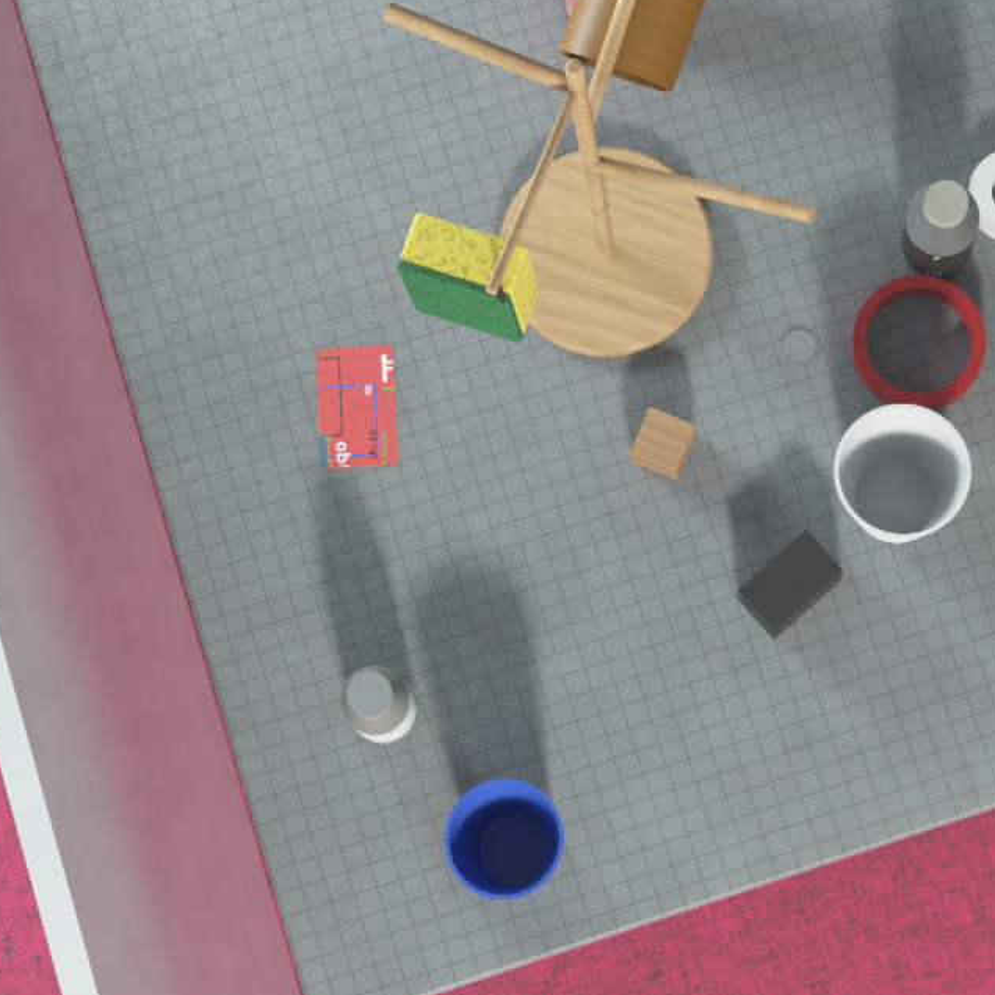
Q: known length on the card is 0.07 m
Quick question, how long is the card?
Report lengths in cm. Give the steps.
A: True size ≈ 7.0 cm (from the question)
So the length is 7.0 cm.
